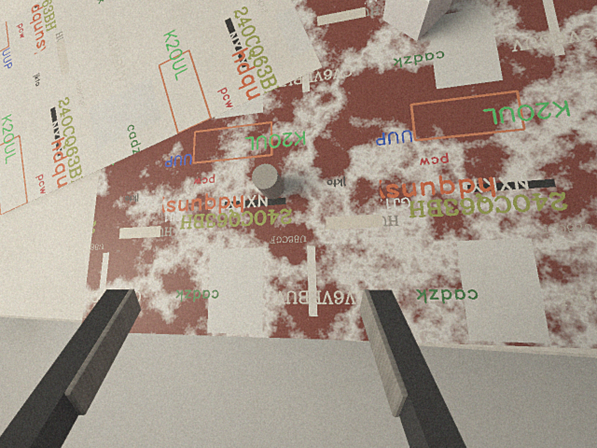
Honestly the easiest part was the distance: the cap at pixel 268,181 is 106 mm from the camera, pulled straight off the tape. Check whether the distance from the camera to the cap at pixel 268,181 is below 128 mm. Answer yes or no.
Yes.
